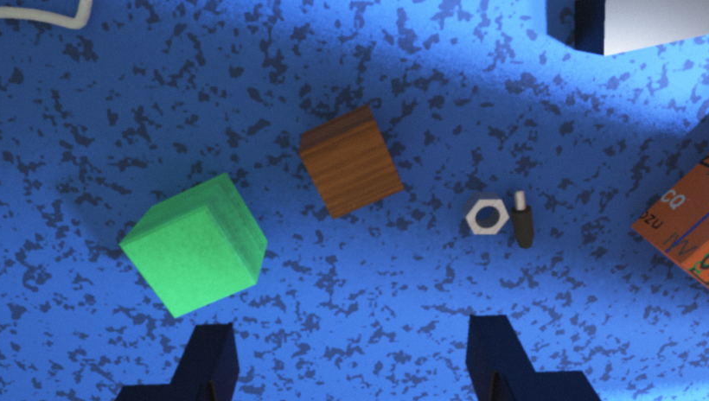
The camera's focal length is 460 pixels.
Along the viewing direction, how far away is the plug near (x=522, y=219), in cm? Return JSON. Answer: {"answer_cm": 23}
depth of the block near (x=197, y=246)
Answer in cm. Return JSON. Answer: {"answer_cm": 19}
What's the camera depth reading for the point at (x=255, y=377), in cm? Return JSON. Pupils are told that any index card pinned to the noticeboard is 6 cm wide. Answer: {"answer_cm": 28}
